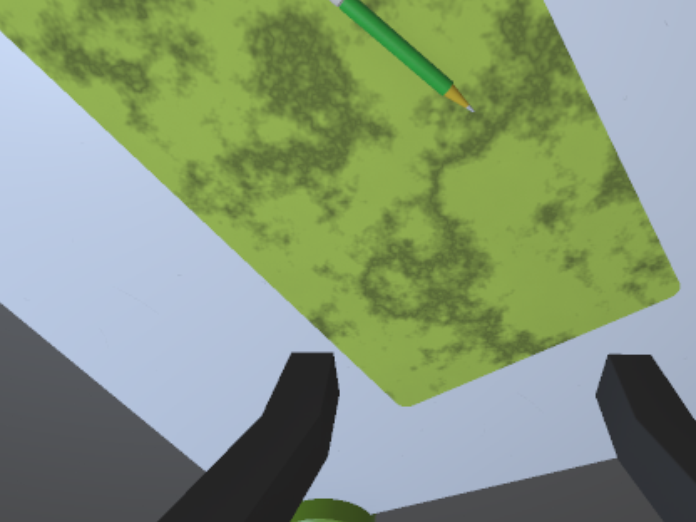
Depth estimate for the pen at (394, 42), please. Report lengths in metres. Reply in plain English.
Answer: That's 0.202 m.
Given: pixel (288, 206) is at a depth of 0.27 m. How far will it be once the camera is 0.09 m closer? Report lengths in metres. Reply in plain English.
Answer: It works out to 0.18 m.
